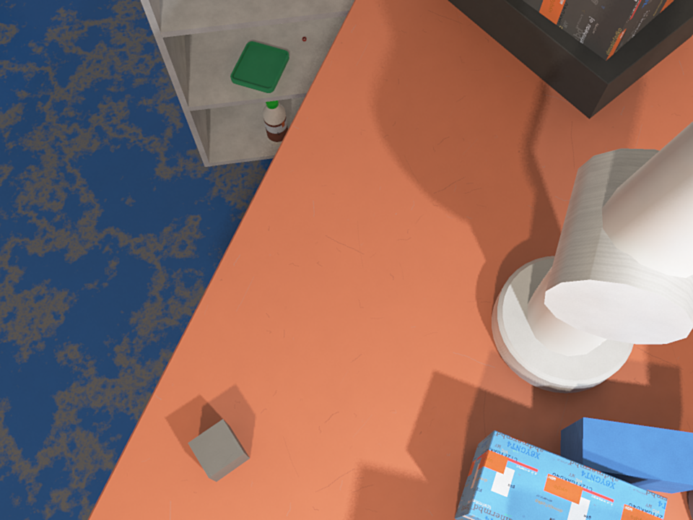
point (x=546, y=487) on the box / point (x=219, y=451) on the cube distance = 26 cm
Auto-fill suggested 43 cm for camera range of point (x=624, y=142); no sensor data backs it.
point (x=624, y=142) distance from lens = 71 cm
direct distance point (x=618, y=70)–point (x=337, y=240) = 33 cm
